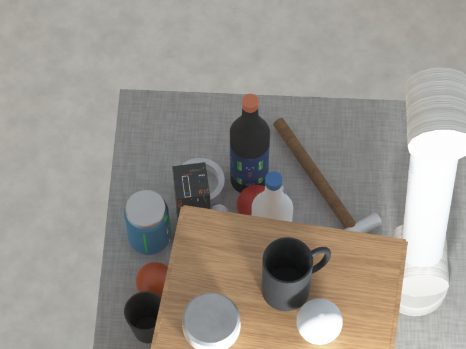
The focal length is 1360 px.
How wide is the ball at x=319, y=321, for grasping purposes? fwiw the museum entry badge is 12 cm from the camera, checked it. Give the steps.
Depth ≈ 196.0 cm
Endpoints: (296, 321), (342, 321)
Span in the image = 342 - 296 = 46 px
Physical span = depth * span in the image / focal length = 196.0 * 46 / 1360 = 6.6 cm
